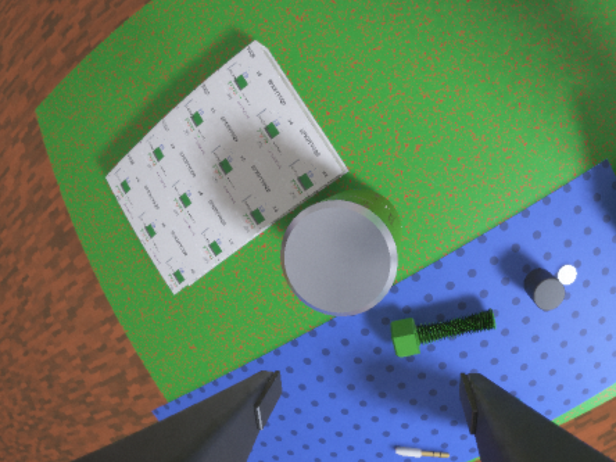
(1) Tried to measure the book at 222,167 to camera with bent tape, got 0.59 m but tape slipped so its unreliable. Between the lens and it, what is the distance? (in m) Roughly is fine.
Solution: 0.34 m or so.
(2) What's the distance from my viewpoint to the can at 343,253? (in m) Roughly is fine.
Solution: 0.25 m from the camera.
